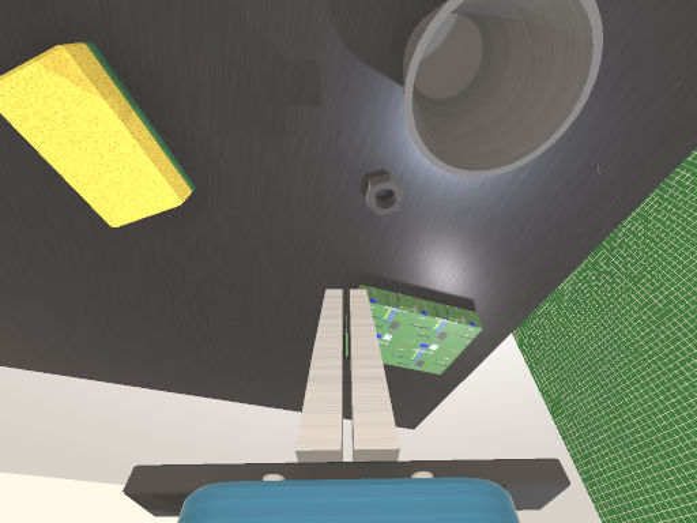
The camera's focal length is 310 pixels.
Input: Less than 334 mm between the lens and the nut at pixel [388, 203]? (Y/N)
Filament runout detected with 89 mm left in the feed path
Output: Y
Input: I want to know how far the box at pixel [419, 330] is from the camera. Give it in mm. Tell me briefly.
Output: The box at pixel [419, 330] sits 313 mm from the camera.
